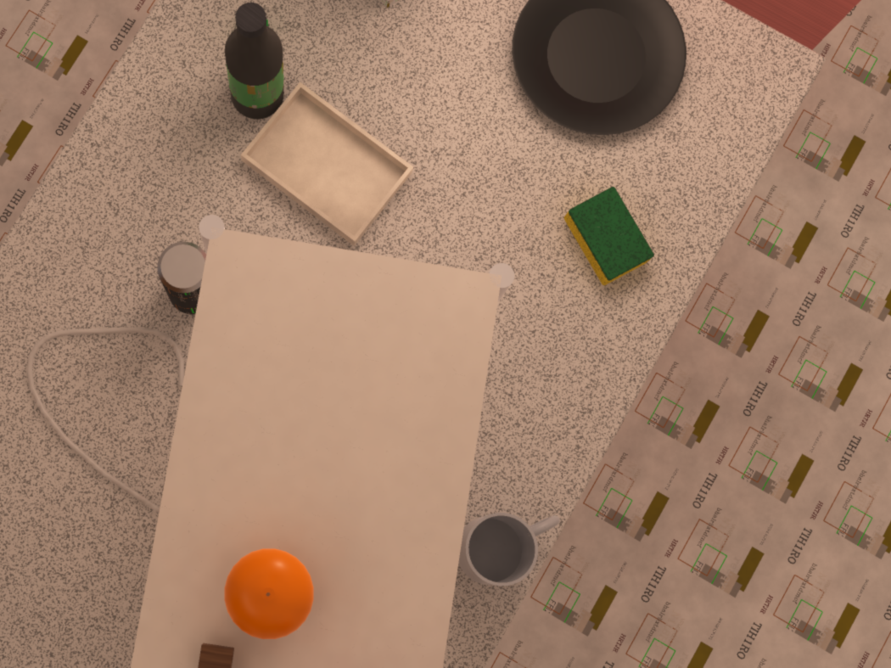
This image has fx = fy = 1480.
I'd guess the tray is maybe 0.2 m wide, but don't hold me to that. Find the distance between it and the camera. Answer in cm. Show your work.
Real span ≈ 16.1 cm
Opposite edges: (269, 119), (383, 206)
Apparent span = √((383 − 269)² + (206 − 119)²) = 143 px
Distance = focal length × real span ÷ apparent span = 1480 × 16.1 ÷ 143 = 166.6 cm
